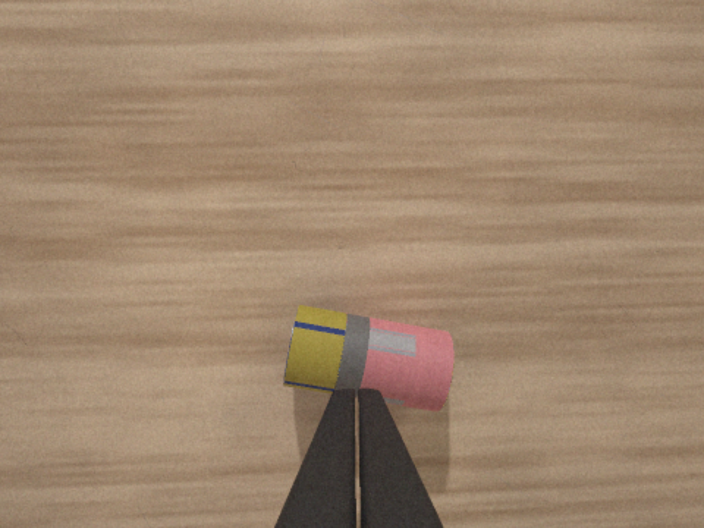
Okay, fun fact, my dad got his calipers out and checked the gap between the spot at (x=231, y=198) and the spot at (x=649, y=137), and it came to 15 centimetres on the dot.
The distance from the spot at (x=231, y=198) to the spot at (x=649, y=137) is 15 centimetres.
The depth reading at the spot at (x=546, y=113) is 16.3 centimetres.
